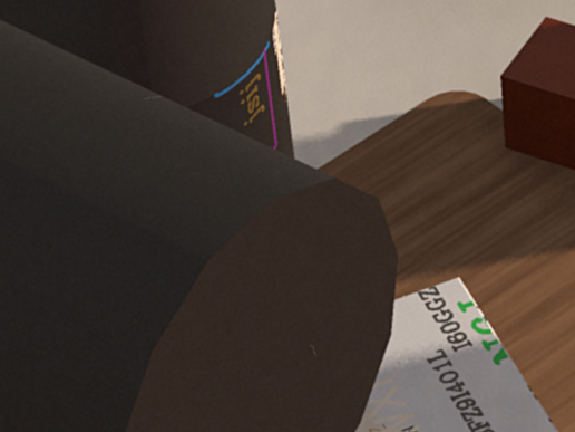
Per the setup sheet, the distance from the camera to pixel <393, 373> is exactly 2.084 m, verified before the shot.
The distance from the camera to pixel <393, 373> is 2.084 m.
